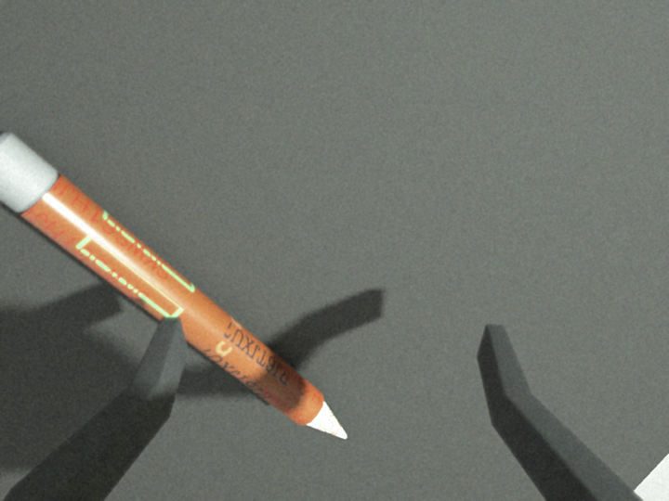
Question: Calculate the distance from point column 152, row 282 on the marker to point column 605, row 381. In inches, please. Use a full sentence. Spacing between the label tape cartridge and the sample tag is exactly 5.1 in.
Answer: From point column 152, row 282 on the marker to point column 605, row 381 it is 6 in.

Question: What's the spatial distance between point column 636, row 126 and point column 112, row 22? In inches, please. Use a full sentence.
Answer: As the crow flies, point column 636, row 126 to point column 112, row 22 is 4.6 in.

